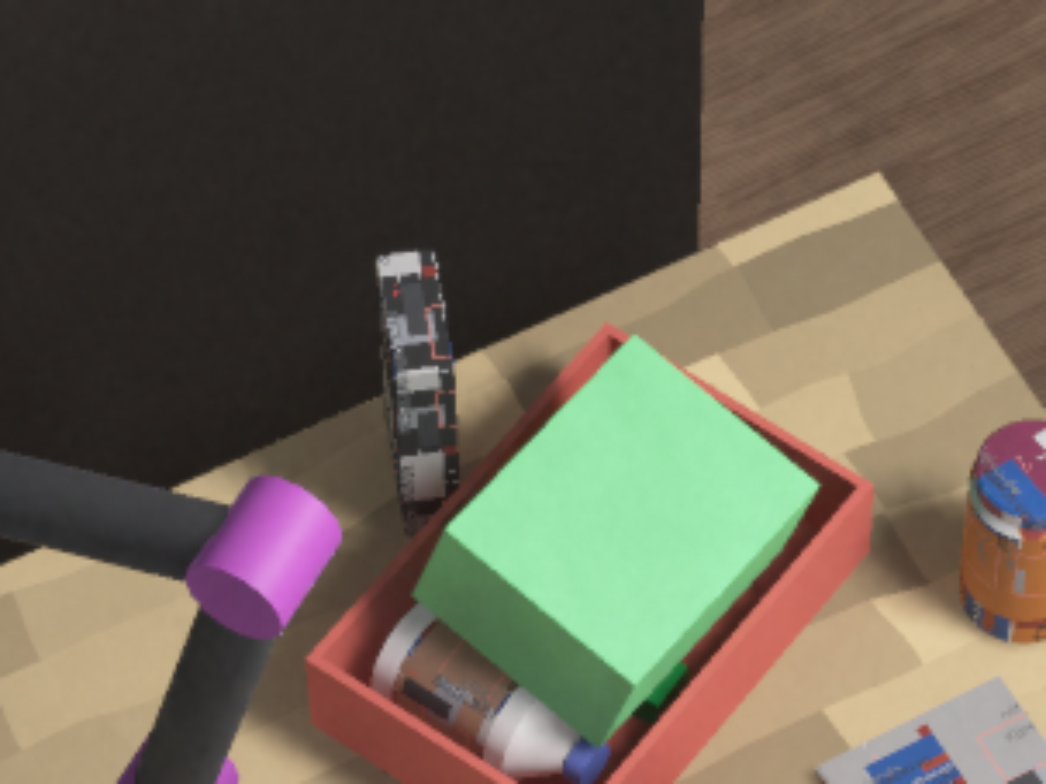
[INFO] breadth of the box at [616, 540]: 0.2 metres
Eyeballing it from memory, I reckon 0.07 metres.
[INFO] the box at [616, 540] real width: 0.2 metres
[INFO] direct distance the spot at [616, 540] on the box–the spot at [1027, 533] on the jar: 0.24 metres
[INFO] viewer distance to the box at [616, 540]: 3.46 metres
